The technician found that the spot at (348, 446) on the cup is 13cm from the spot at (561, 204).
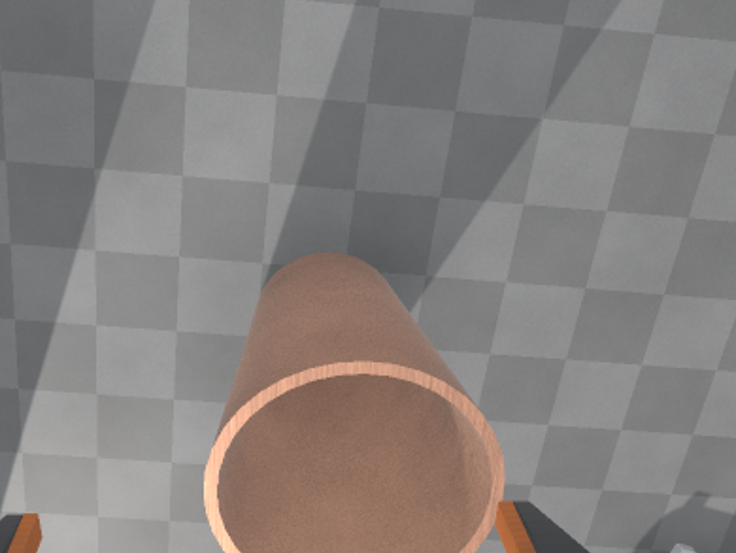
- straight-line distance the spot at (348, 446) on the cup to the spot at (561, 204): 13cm
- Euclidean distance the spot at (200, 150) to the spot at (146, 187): 3cm
